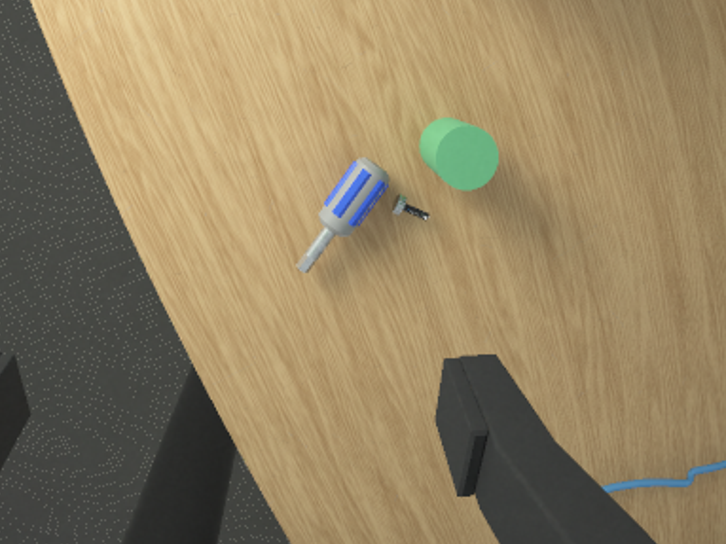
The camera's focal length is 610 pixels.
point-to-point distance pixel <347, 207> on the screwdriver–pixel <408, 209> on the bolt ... 40 mm
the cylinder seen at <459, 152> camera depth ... 307 mm
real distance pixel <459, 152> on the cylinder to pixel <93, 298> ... 1255 mm
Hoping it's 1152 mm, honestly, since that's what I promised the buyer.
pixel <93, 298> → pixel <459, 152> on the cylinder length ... 1255 mm
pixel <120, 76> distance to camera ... 327 mm
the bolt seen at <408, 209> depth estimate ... 359 mm
